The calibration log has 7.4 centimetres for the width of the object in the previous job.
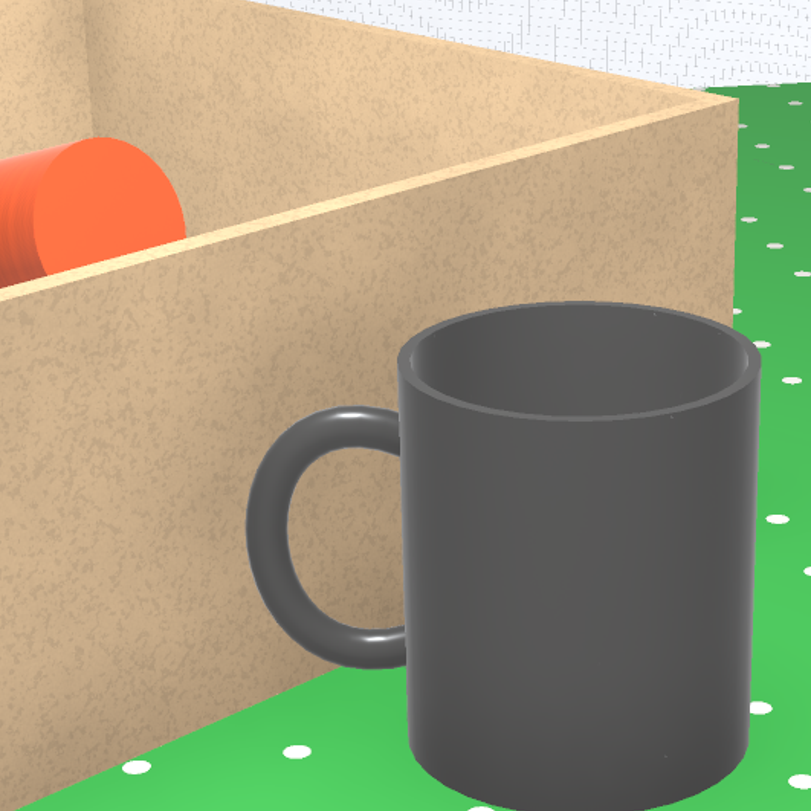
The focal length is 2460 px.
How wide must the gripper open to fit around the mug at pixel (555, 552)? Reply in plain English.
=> Probably around 11.8 centimetres.
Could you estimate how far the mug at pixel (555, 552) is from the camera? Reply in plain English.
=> It's 53.4 centimetres away.
